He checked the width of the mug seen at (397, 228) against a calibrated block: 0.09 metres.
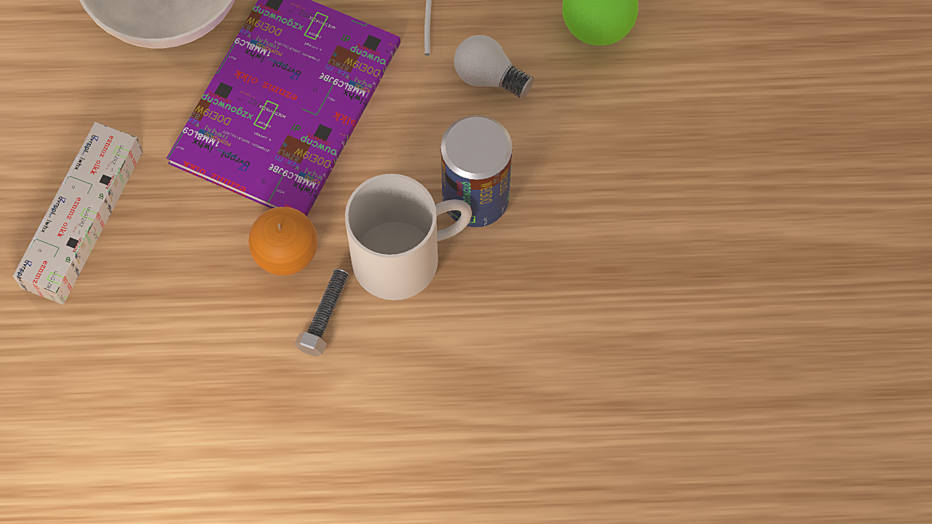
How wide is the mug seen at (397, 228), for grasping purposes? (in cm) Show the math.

Physical span = 9.0 cm (from the question)
Answer: 9.0 cm
